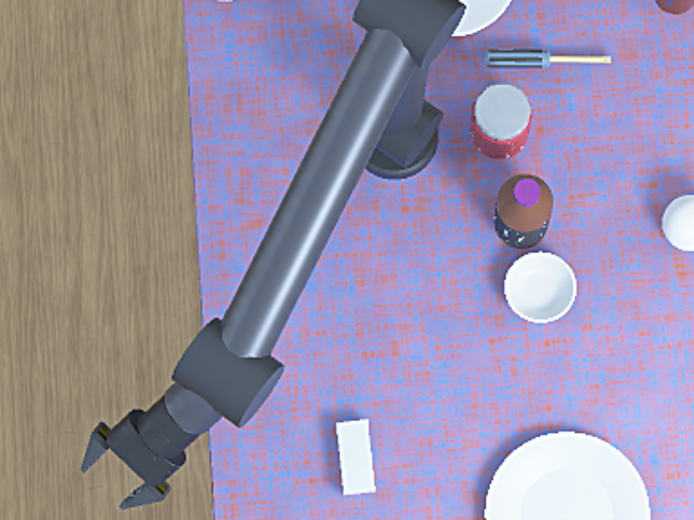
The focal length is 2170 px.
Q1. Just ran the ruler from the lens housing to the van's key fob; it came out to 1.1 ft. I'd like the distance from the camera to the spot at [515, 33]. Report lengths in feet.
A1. approximately 8.7 ft

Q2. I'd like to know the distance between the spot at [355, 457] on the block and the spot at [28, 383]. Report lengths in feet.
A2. approximately 3 ft

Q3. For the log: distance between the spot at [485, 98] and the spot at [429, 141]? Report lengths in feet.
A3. approximately 0.3 ft

